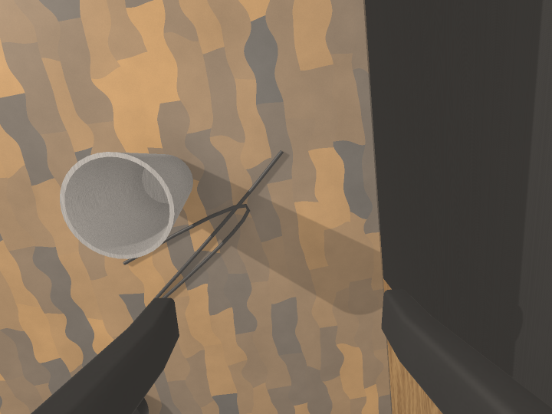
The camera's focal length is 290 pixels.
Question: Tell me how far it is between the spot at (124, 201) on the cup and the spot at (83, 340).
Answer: 198 mm

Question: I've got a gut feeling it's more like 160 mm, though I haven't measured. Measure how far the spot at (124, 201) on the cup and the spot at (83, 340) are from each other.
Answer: Looks like 198 mm.

